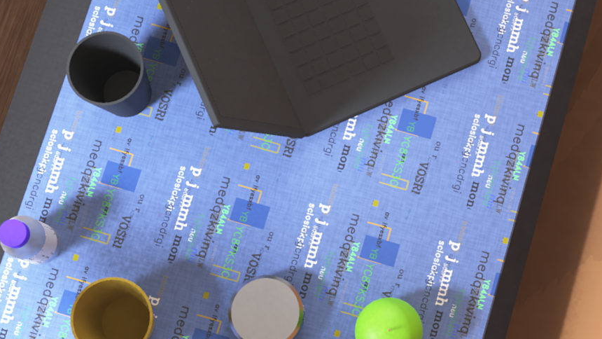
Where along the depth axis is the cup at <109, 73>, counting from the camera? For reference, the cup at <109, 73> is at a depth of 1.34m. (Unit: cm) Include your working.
Depth = 134.0 cm (from the question)
Answer: 134.0 cm
